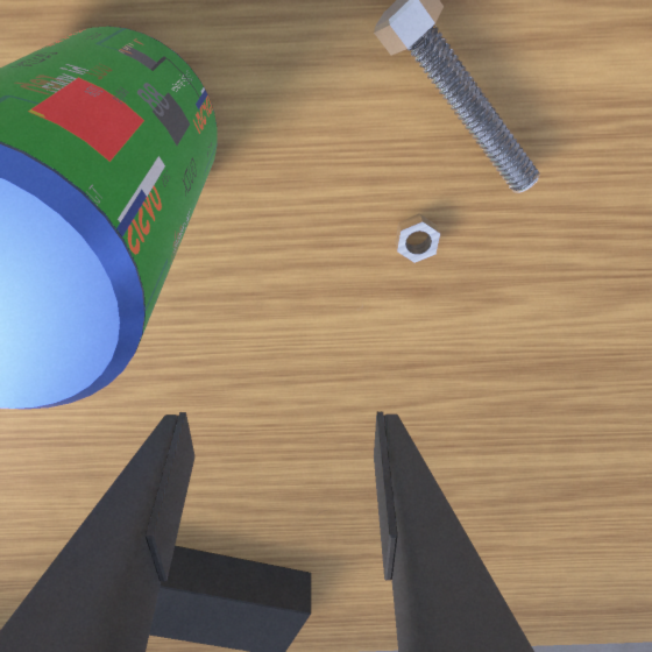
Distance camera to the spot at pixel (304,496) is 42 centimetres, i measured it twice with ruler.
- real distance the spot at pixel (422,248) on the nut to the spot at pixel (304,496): 21.3 centimetres
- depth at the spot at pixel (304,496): 42 centimetres
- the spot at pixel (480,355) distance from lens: 34.8 centimetres
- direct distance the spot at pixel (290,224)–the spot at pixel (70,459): 23.2 centimetres
